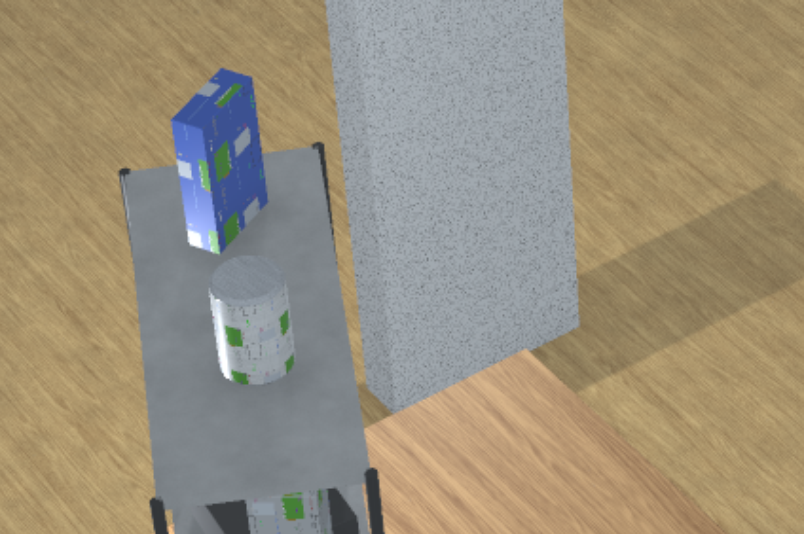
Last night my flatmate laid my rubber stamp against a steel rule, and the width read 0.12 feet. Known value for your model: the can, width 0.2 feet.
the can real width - 0.2 feet.
